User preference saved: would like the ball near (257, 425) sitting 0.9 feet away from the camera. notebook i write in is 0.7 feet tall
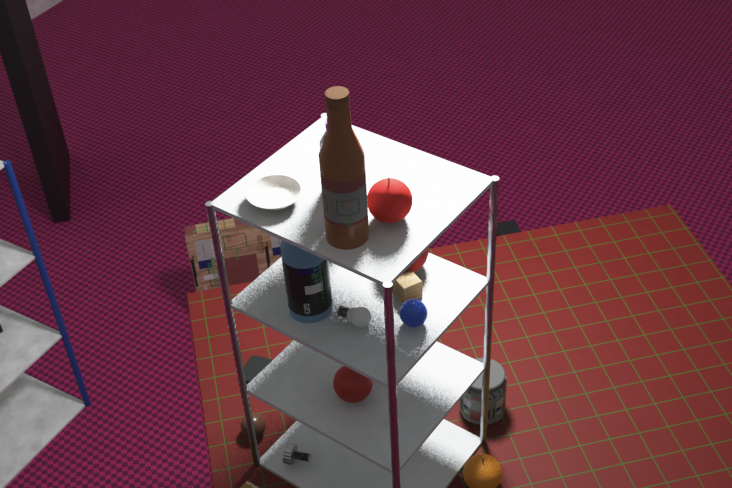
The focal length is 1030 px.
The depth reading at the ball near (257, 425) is 6.2 feet.
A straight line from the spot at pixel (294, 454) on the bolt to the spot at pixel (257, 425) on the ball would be 0.3 feet long.
